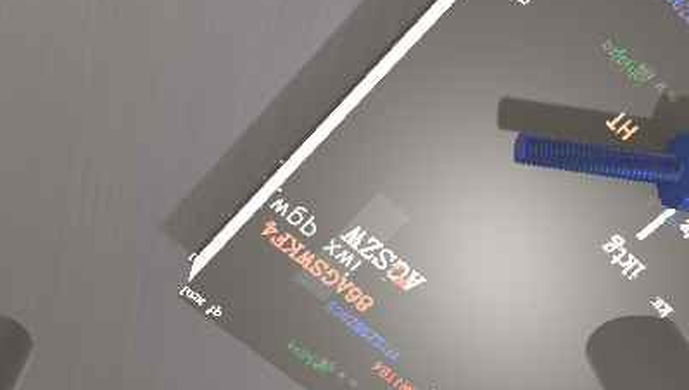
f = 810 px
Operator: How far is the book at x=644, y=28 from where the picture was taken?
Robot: ~20 cm
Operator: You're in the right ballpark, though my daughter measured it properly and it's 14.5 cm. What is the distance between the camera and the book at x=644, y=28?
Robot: 14.5 cm
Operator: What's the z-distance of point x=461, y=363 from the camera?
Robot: ~17.2 cm
